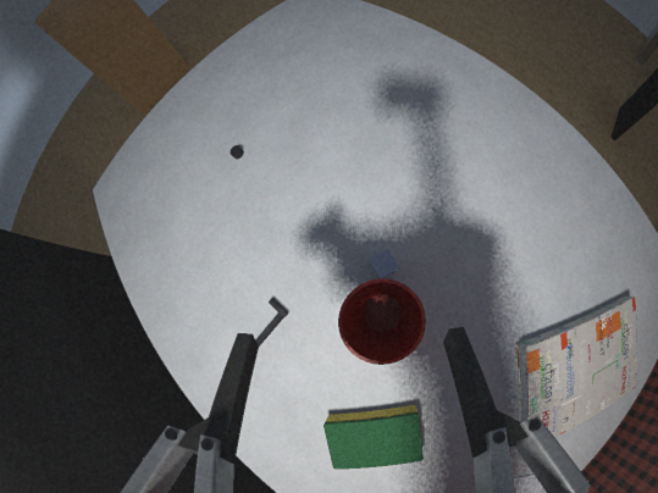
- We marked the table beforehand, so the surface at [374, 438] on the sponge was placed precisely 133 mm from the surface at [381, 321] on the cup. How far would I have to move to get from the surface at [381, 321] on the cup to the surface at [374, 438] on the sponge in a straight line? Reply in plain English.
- According to the information above, 133 mm.
